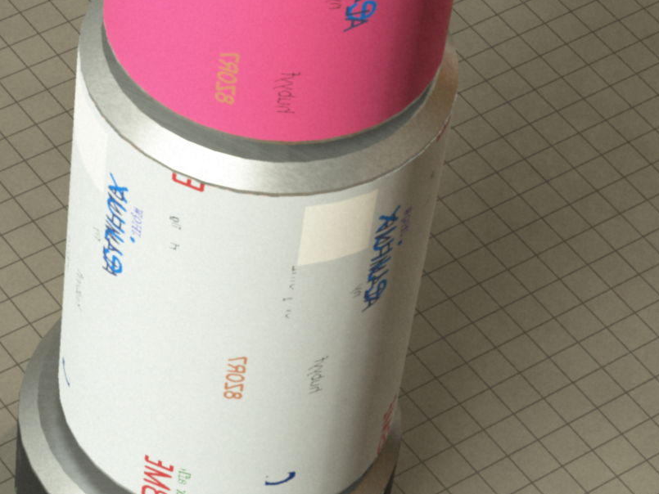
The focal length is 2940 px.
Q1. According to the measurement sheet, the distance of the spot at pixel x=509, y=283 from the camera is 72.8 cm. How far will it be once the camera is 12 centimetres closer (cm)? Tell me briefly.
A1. That would be 60.8 centimetres.

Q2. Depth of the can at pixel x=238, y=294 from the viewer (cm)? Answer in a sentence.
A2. The distance from the camera to the can at pixel x=238, y=294 is 56.7 centimetres.

